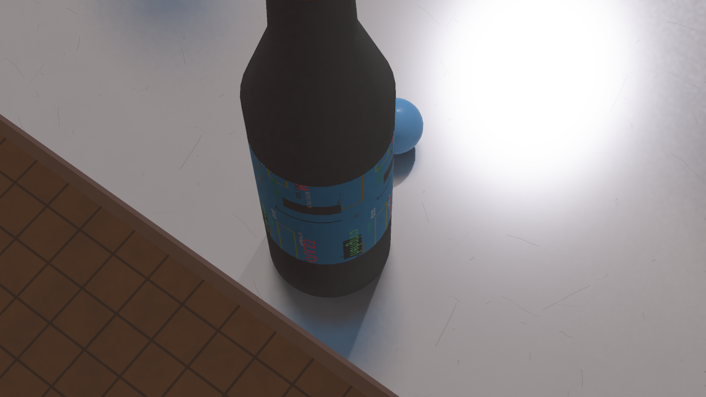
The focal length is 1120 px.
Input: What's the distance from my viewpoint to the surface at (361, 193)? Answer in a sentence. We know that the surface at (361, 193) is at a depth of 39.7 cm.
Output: That's 39.7 cm.
